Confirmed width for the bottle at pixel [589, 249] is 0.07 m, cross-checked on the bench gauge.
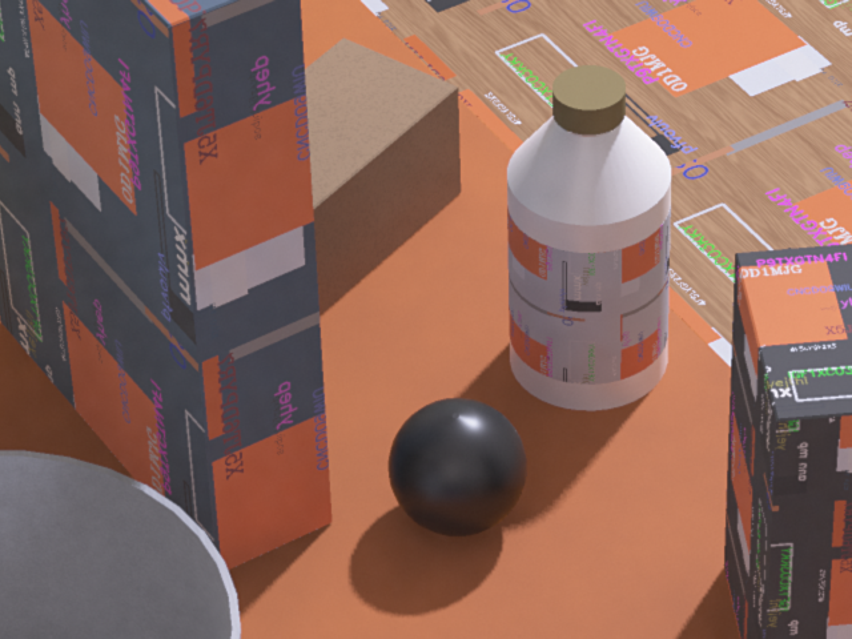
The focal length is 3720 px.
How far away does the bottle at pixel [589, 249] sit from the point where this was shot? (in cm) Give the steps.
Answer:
Actual span = 7.0 cm (as stated)
Edge pixels: (507, 237), (668, 237)
Span in pixels = 668 − 507 = 161 px
Depth = focal length × actual span ÷ span in pixels = 3720 × 7.0 ÷ 161 = 161.7 cm
